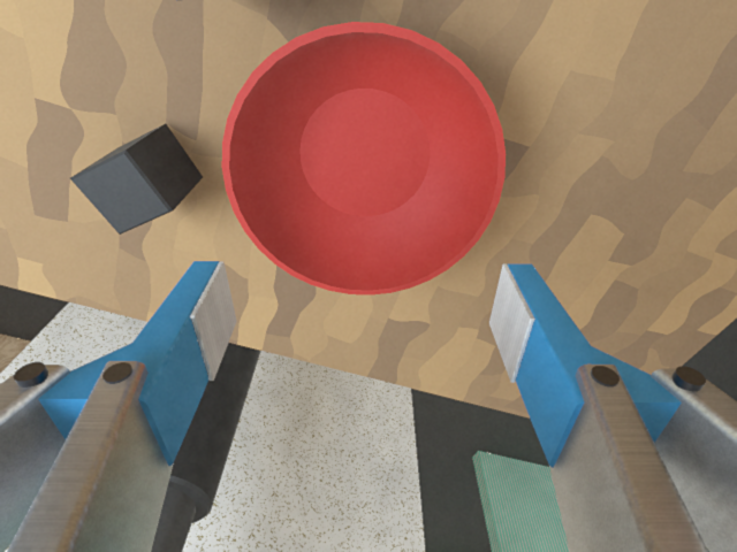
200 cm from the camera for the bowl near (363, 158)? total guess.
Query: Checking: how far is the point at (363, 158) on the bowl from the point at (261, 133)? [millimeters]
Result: 48 mm
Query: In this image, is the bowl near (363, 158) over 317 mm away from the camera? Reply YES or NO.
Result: NO
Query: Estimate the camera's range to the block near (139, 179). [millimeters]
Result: 171 mm
